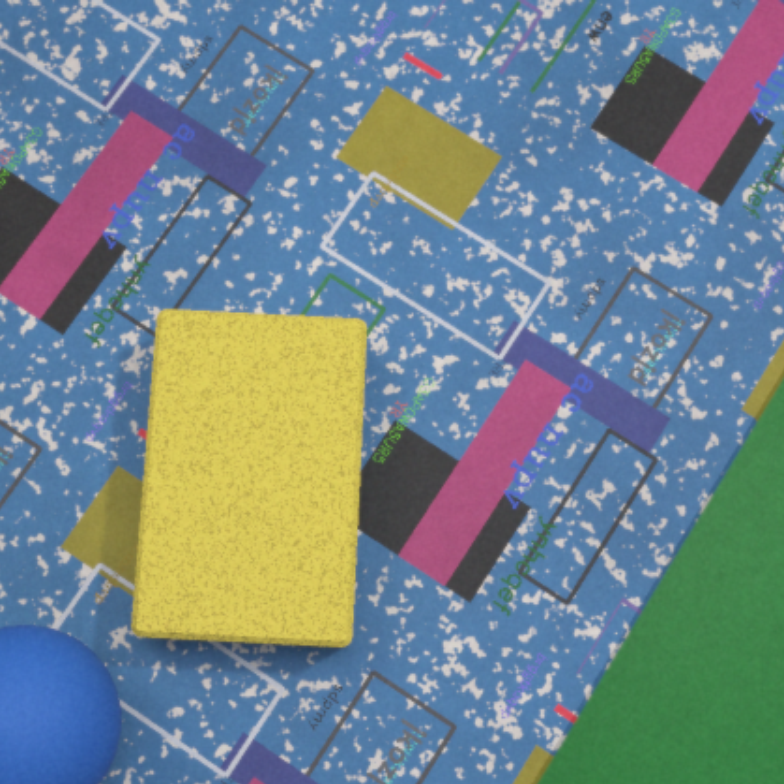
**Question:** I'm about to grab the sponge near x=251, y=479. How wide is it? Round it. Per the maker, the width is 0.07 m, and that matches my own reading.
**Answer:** 0.07 m

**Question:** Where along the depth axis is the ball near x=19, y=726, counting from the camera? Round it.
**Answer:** 0.33 m

